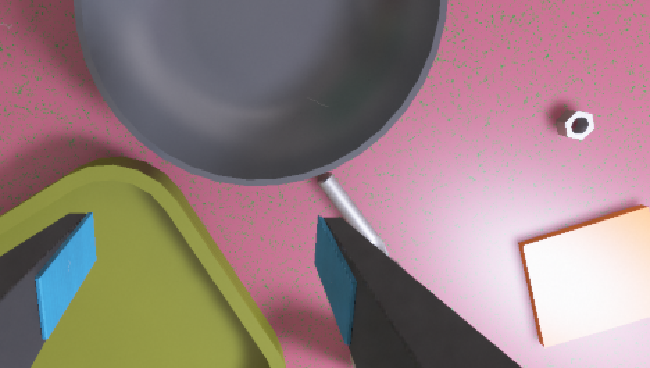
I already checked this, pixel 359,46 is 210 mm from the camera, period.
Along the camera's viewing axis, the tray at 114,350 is 231 mm out.
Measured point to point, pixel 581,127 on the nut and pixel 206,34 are 197 mm apart.
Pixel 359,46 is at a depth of 210 mm.
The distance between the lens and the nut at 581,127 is 256 mm.
